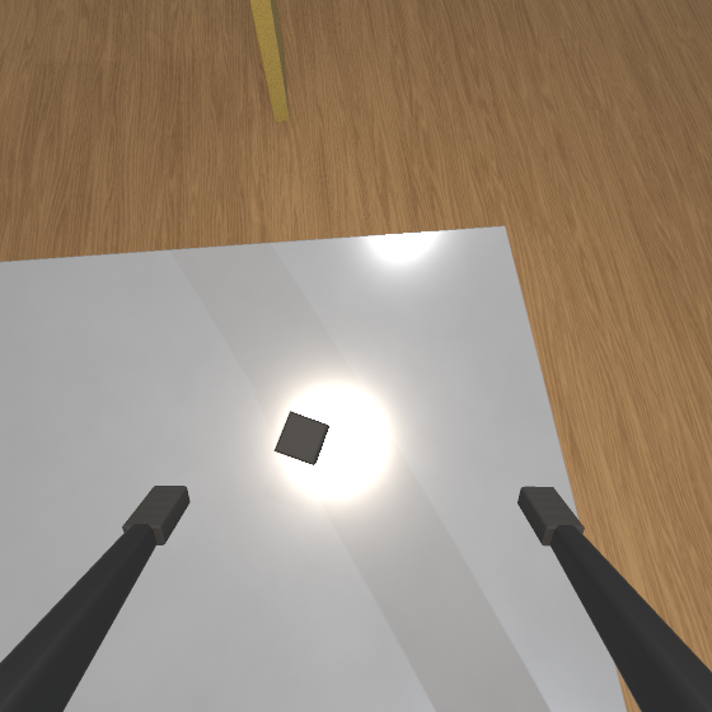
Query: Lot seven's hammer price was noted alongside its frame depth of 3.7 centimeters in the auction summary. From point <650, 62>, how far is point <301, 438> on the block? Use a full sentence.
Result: Taking depth into account, point <301, 438> on the block and point <650, 62> are 260.6 centimeters apart.
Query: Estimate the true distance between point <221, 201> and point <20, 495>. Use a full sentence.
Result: Measured point to point, point <221, 201> and point <20, 495> are 140 centimeters apart.
